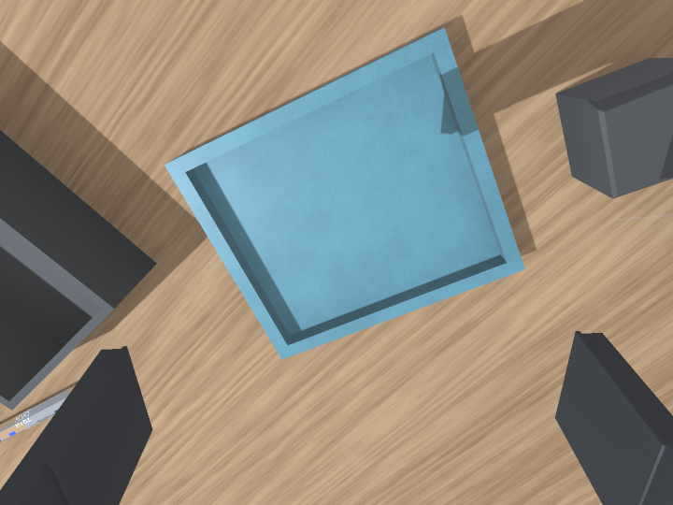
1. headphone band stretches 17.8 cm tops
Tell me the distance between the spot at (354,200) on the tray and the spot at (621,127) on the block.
10.4 cm
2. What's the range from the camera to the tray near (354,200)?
20.7 cm
